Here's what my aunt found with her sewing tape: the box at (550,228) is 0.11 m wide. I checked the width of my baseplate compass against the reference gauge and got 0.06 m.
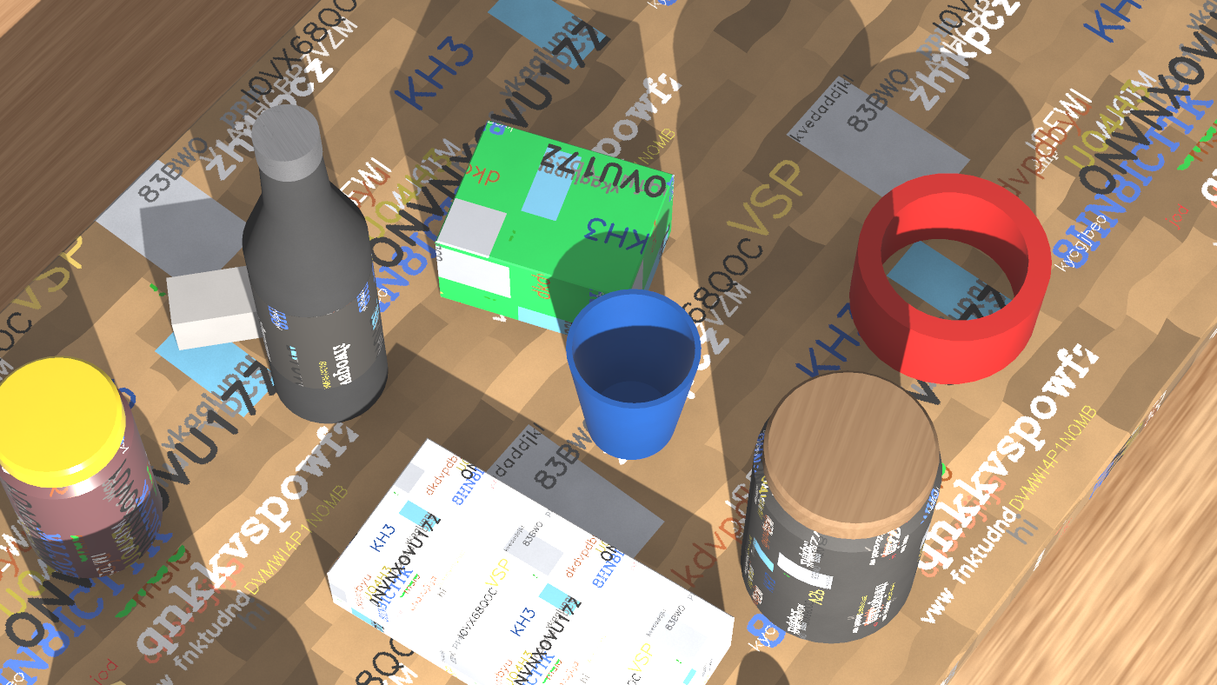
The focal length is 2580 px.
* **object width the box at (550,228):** 0.11 m
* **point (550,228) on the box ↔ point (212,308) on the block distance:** 0.18 m
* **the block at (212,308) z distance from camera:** 1.31 m
